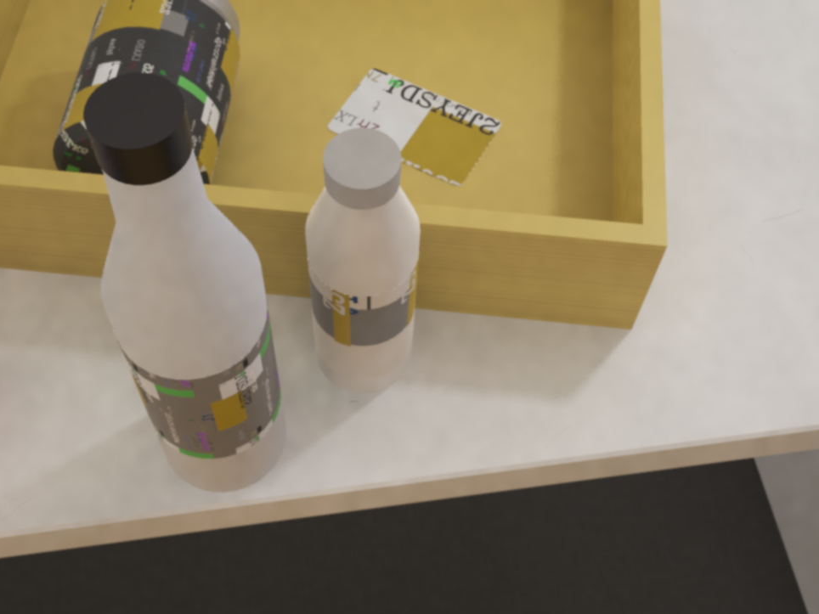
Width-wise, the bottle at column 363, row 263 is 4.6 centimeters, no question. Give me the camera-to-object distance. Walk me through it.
Physical size ≈ 4.6 cm (given)
Edge pixels: (307, 260), (417, 260)
Size in pixels = 417 - 307 = 110 px
Focal length ≈ 1060 px
Distance = focal length * physical size / size in pixels = 1060 * 4.6 / 110 = 44.3 cm
